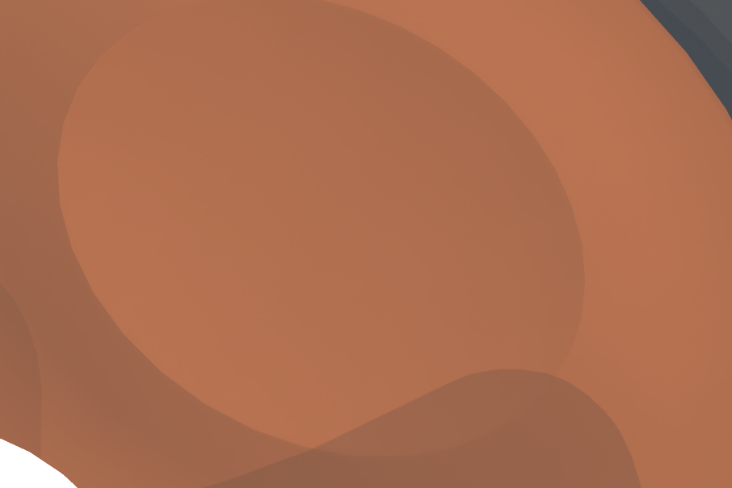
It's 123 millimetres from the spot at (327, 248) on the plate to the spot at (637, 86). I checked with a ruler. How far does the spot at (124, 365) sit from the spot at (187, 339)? 19 millimetres
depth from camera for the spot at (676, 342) The camera is 423 millimetres from the spot at (676, 342).
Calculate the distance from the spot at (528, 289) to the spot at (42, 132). I get 139 millimetres.
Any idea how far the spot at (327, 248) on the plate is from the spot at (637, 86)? It's 123 millimetres.
